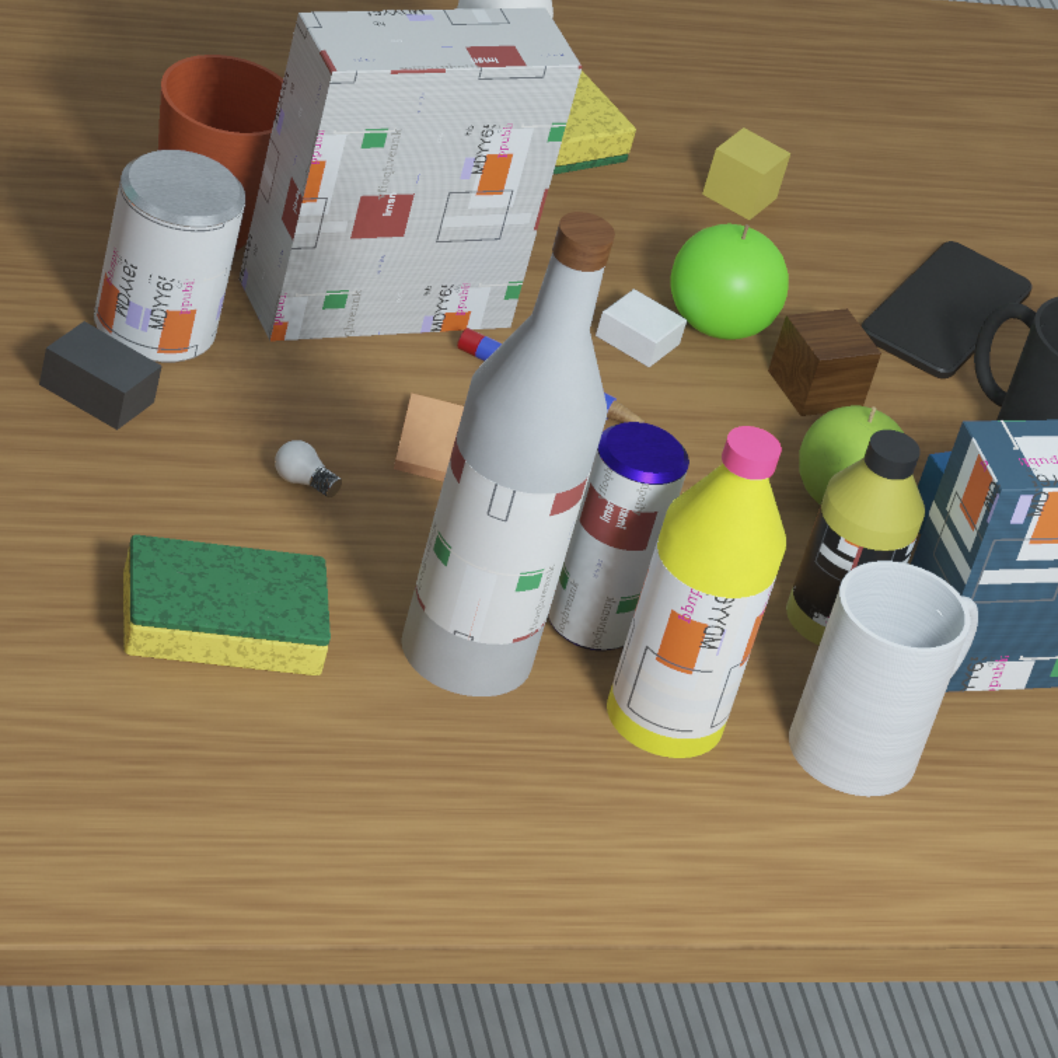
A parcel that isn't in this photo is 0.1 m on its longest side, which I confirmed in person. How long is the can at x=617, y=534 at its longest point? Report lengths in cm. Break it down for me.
Distance ≈ 240.2 cm
Opposite edges: (586, 647), (652, 425)
Span in the image = √((652 - 586)² + (647 - 425)²) = 232 px
Focal length ≈ 4230 px
Actual span = distance × span in the image / focal length = 240.2 × 232 / 4230 = 13.2 cm
